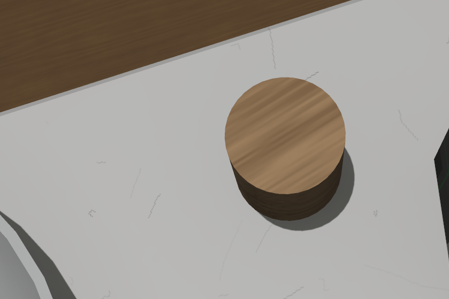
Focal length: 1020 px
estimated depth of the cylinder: 10.9 in.
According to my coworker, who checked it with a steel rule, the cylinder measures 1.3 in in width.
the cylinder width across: 1.3 in.
